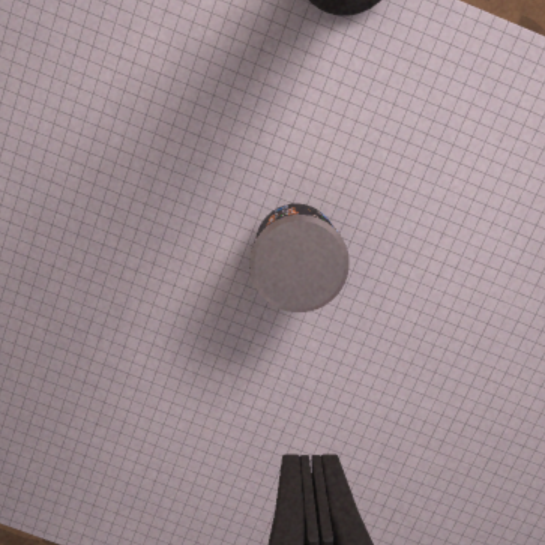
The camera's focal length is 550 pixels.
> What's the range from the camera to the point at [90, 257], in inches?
20.3 inches.
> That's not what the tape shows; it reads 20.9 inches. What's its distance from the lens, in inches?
20.9 inches.
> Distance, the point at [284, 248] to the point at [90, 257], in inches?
8.7 inches.
